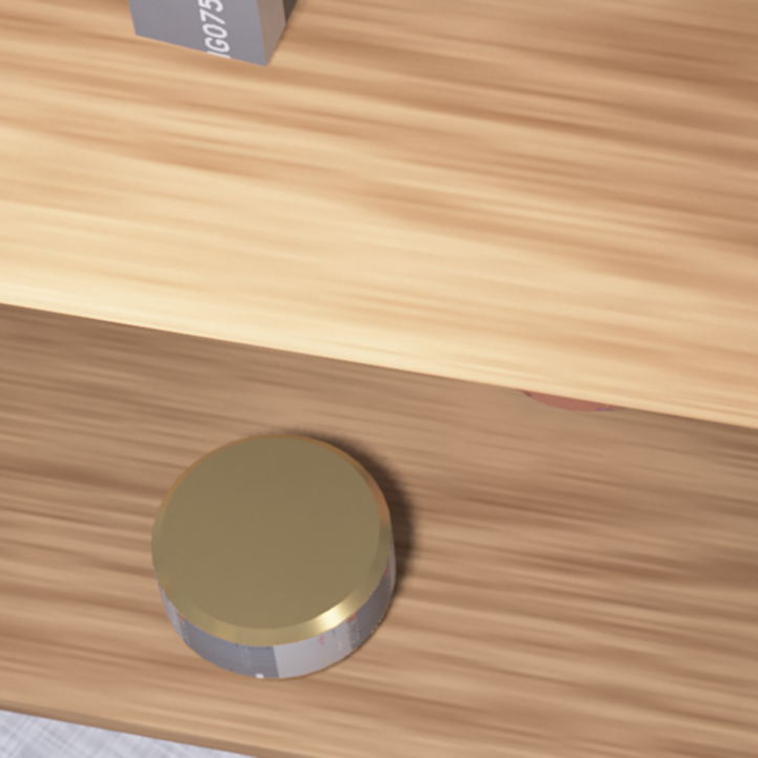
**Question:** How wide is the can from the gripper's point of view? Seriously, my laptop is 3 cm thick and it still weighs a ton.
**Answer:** 8.3 cm

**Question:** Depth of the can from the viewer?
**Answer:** 93.3 cm

